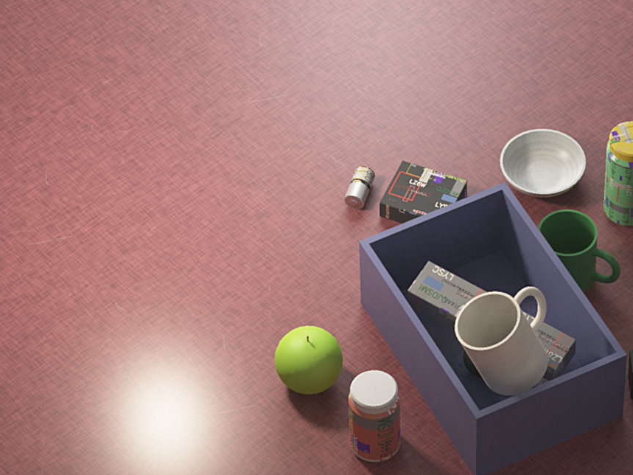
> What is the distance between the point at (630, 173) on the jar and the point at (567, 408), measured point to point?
1.1ft.
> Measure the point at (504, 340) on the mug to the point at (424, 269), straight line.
0.7ft.
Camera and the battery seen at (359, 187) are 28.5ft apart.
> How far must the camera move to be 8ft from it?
20.5ft.
